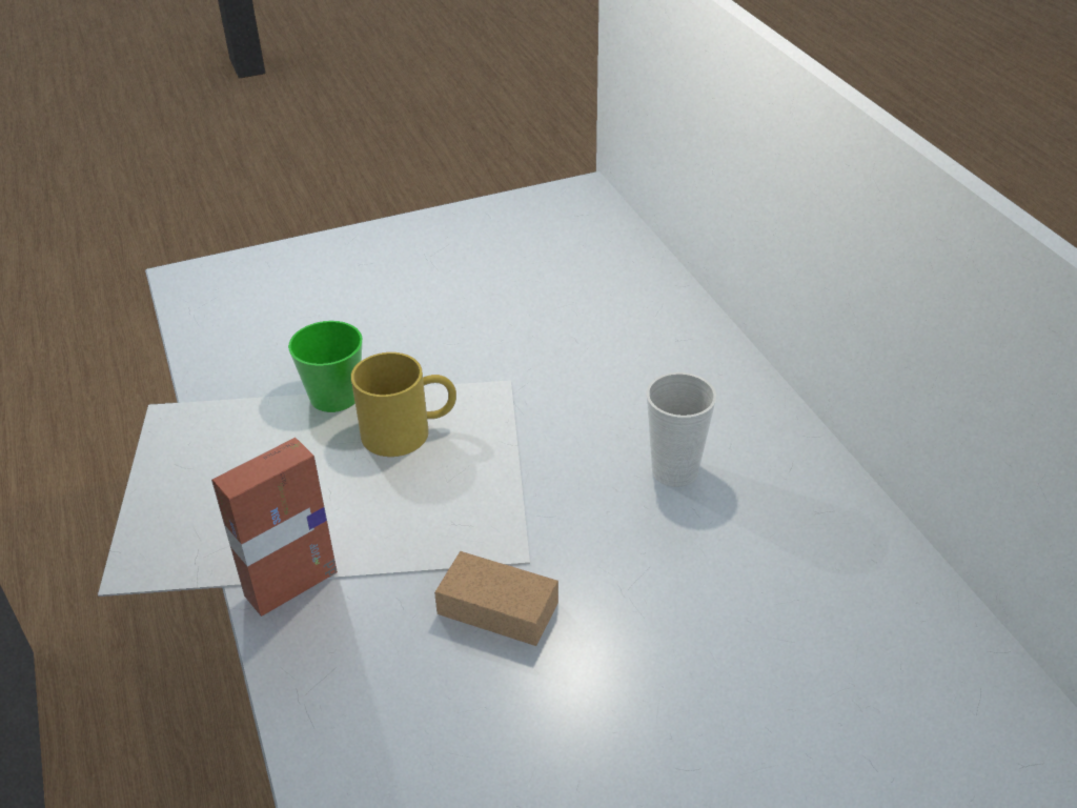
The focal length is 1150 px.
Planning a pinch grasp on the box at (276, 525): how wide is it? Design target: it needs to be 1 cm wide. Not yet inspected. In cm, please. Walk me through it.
Depth ≈ 111.7 cm
Endpoints: (228, 541), (325, 513)
Apparent size = √((325 - 228)² + (541 - 513)²) = 101 px
Physical size = depth × apparent size / focal length = 111.7 × 101 / 1150 = 9.8 cm
